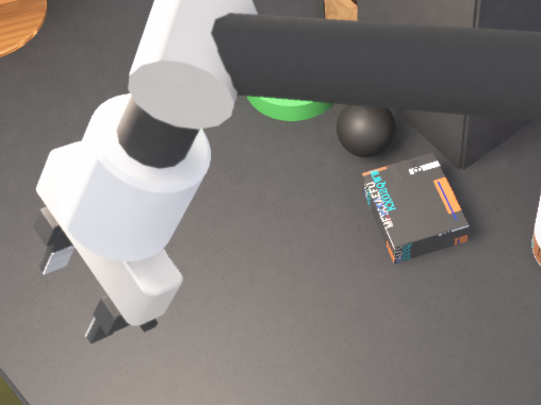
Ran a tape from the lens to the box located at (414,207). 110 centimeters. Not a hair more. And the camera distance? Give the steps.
Depth = 110.0 cm, as given
So the depth is 110.0 cm.
